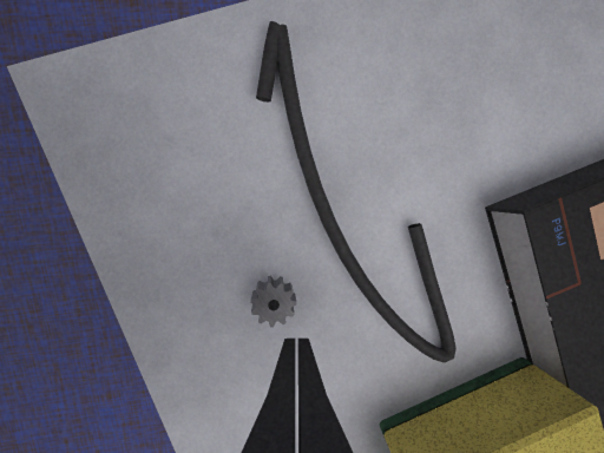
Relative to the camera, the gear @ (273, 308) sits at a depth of 0.134 meters.
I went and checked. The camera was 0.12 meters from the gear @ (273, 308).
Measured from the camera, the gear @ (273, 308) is 0.12 meters away.
